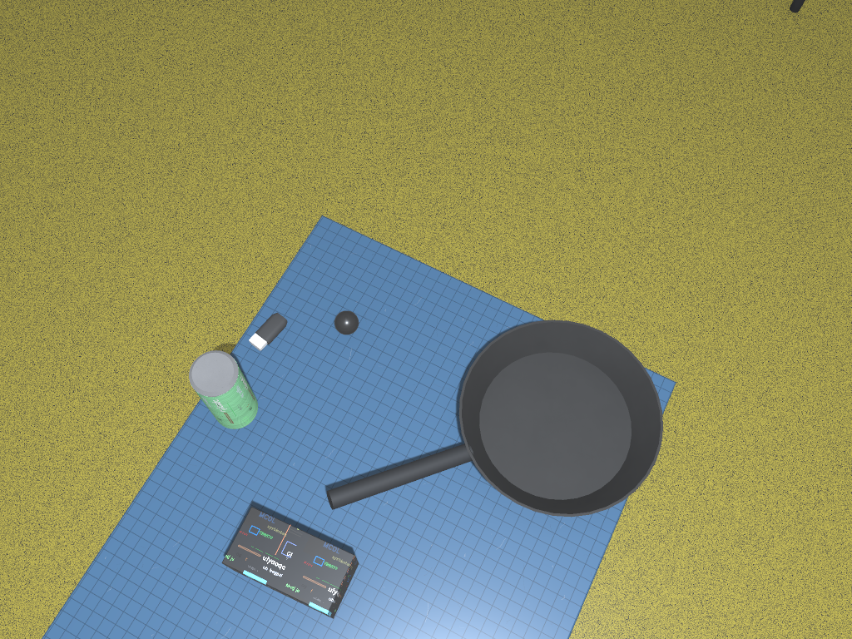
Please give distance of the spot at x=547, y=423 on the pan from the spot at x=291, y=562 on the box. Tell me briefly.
Around 0.346 metres, point to point.
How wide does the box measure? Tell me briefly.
Probably around 0.066 metres.
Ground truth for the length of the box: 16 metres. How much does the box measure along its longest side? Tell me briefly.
It looks closer to 0.13 metres, so I'd double-check that 16 metres.
